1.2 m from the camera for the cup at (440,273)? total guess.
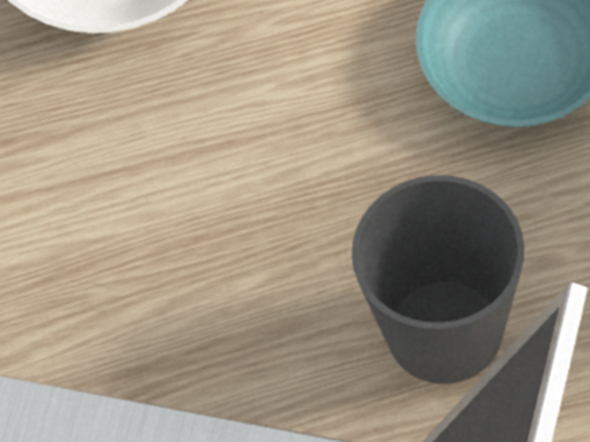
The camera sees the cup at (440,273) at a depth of 1.9 m.
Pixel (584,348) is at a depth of 1.89 m.
